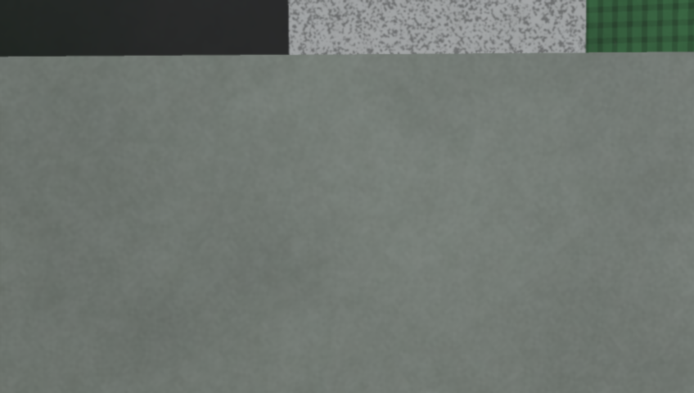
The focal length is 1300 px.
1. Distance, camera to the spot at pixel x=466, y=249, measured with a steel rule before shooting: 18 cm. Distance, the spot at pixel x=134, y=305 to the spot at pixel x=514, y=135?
Measured in 3D, the distance from the spot at pixel x=134, y=305 to the spot at pixel x=514, y=135 is 5.7 cm.
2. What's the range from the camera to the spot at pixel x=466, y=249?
The spot at pixel x=466, y=249 is at a depth of 18 cm.
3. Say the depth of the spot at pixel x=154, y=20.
Relative to the camera, the spot at pixel x=154, y=20 sits at a depth of 90.8 cm.
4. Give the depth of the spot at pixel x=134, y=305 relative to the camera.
Along the camera's viewing axis, the spot at pixel x=134, y=305 is 17.6 cm out.
